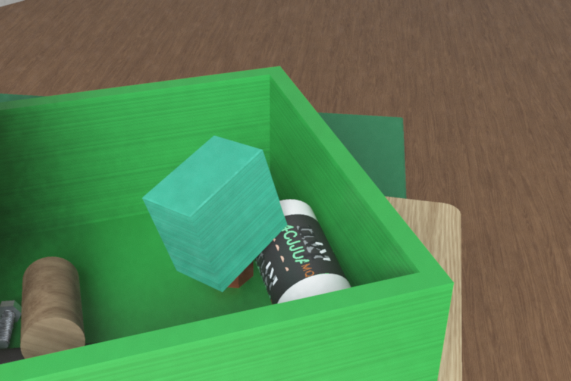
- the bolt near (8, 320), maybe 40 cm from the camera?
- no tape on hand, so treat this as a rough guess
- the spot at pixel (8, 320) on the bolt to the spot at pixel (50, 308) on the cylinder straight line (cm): 7.5
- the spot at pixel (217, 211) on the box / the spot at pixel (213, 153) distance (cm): 4.5
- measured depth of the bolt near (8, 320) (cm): 53.7
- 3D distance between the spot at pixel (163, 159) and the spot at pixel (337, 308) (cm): 29.6
